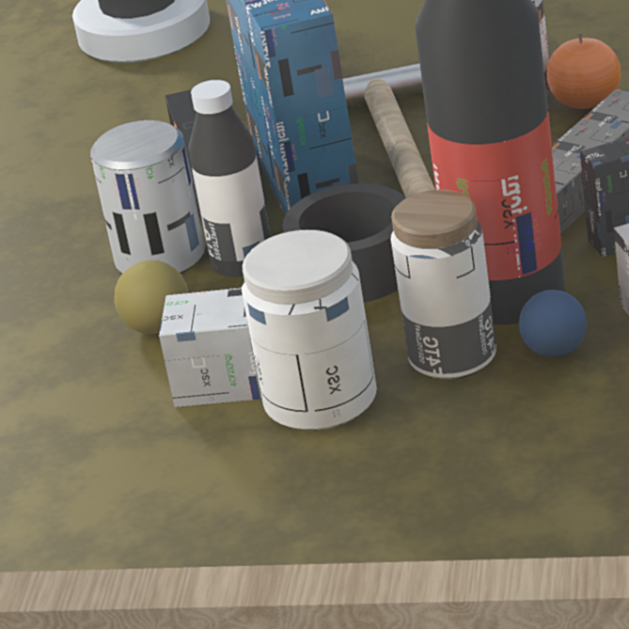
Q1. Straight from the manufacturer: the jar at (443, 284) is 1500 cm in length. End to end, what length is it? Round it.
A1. That 1500 cm doesn't fit this picture. I'd estimate 14 cm.

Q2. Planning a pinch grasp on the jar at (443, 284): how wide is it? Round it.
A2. I'd put it at 6 cm.

